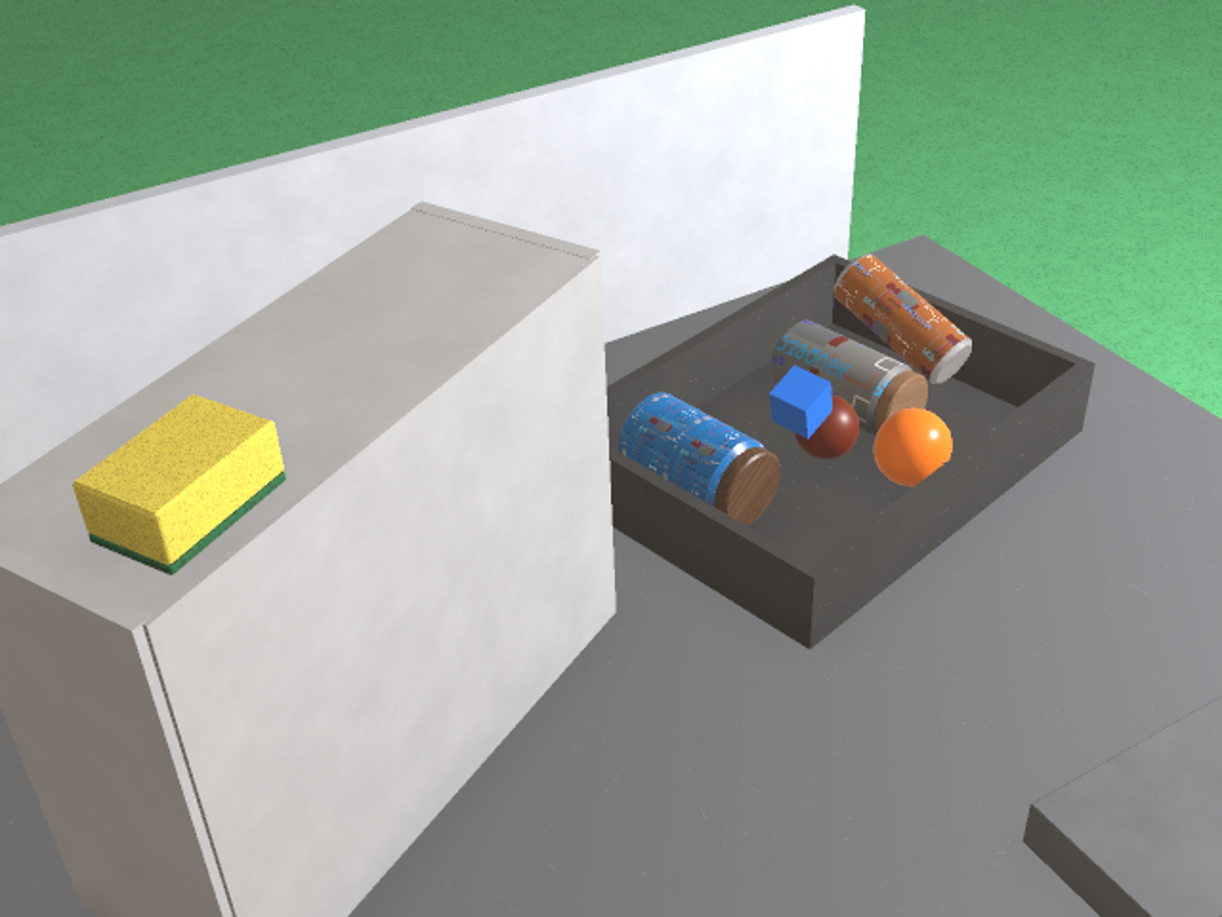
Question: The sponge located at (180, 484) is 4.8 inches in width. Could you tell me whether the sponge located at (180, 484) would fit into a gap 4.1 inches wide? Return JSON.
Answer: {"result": false}

